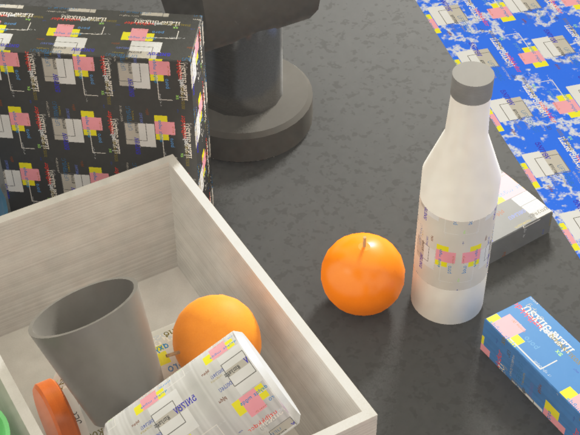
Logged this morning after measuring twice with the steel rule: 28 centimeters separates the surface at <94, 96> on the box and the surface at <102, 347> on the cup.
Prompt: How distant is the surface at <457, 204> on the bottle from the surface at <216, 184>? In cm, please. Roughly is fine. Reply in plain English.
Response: I get 33 centimeters.

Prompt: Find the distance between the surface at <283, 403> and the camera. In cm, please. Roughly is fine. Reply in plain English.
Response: 92 centimeters.

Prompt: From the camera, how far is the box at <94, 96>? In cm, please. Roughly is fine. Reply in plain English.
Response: That's 114 centimeters.

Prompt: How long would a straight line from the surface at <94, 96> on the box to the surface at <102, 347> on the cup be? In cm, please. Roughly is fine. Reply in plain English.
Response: 28 centimeters

